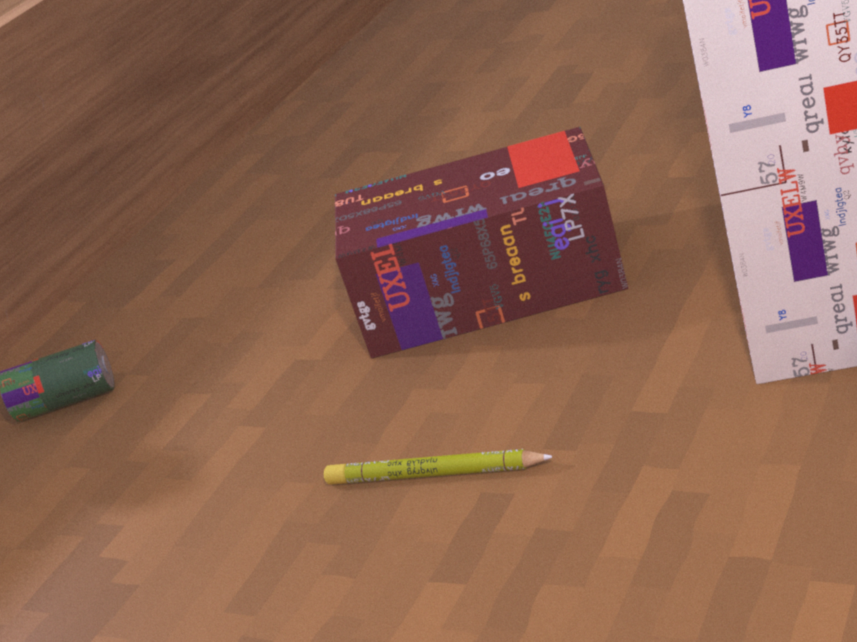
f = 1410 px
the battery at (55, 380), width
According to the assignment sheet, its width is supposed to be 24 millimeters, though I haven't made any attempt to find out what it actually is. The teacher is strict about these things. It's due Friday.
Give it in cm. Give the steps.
Depth ≈ 85.5 cm
Edges: (47, 356), (64, 405)
Span in the image = sqrt((64 - 47)^2 + (405 - 356)^2) = 52 px
Physical span = depth * span in the image / focal length = 85.5 * 52 / 1410 = 3.2 cm
